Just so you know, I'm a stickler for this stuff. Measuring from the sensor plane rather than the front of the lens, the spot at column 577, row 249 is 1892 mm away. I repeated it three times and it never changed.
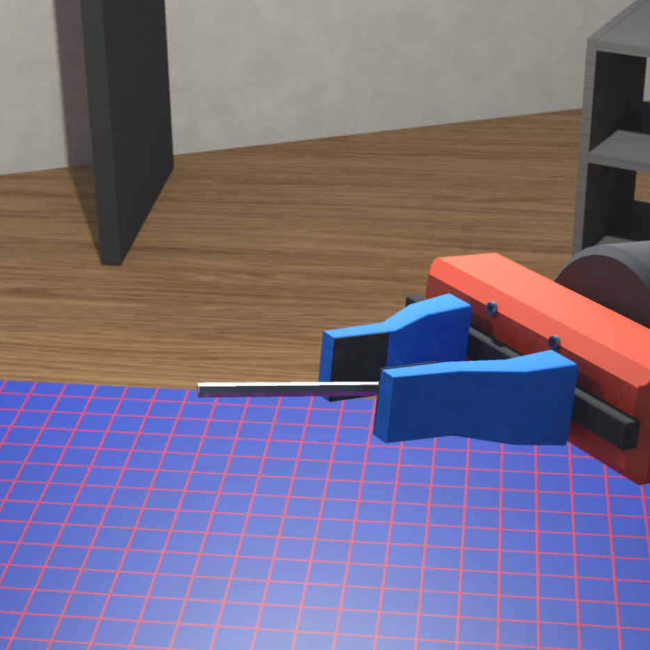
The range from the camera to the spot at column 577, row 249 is 1892 mm.
